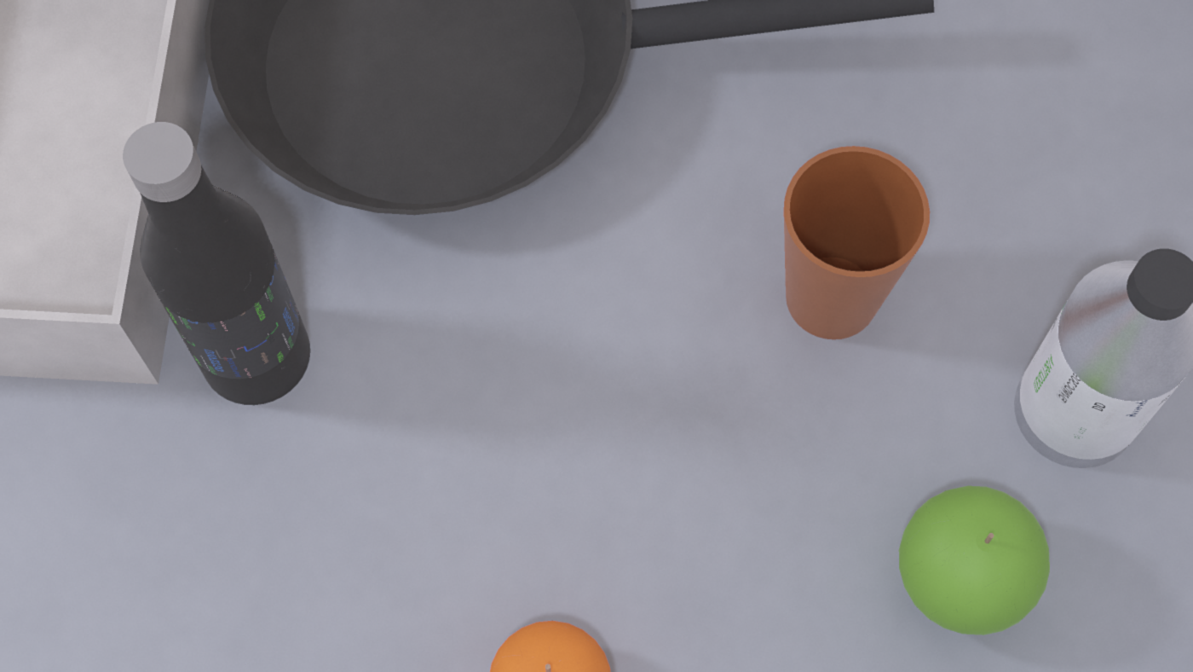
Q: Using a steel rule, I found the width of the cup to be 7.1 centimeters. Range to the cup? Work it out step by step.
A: Real size = 7.1 cm (as stated)
Opposite edges: (784, 242), (922, 242)
Size in pixels = 922 - 784 = 138 px
Focal length ~ 1800 px
Distance = focal length * real size / size in pixels = 1800 * 7.1 / 138 = 92.6 cm
